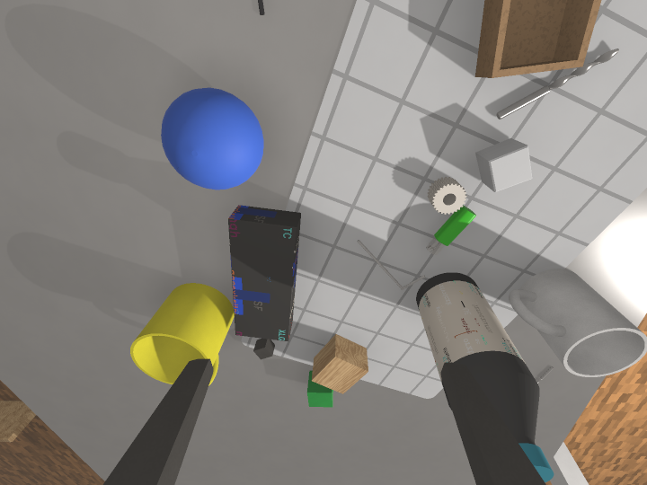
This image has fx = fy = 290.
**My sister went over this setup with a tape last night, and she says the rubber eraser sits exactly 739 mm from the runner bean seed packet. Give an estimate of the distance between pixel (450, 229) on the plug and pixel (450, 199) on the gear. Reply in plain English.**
My estimate is 30 mm.

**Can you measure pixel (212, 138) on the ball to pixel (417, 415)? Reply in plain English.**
About 496 mm.

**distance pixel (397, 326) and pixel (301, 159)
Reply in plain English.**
approx 238 mm

